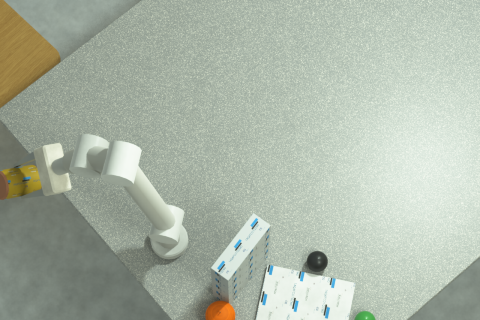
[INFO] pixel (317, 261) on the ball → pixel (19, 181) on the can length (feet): 2.7
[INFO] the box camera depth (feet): 11.6
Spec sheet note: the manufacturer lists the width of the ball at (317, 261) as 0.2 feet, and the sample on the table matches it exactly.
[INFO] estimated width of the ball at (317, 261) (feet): 0.2
